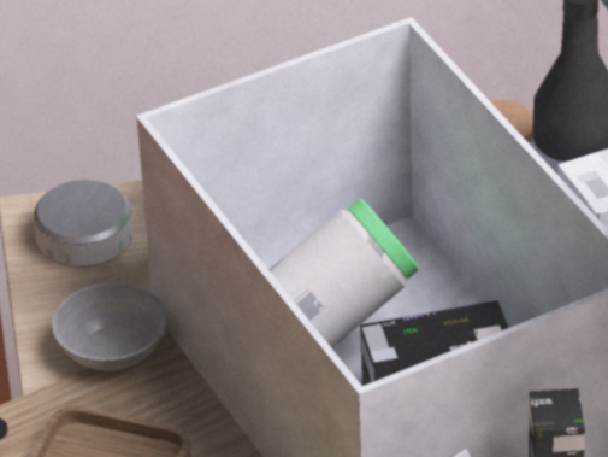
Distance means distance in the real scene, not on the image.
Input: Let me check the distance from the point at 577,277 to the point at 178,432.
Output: approx. 0.36 m
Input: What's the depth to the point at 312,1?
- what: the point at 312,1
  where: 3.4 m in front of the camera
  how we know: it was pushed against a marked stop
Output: 3.4 m
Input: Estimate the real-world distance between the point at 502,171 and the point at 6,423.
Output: approx. 0.46 m
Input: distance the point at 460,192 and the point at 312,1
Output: approx. 0.49 m
